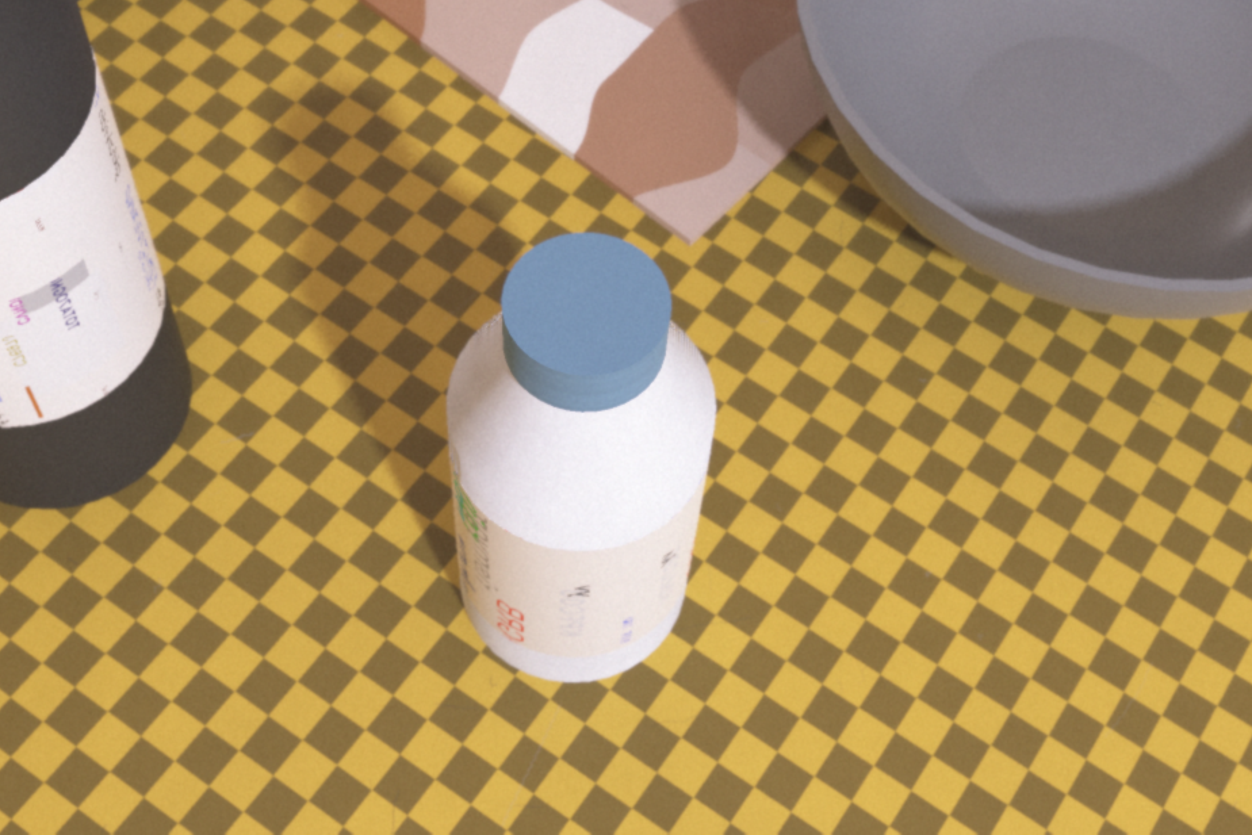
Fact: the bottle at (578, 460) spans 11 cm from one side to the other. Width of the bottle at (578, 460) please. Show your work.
Actual span = 11.0 cm (as stated)
So the width is 11.0 cm.
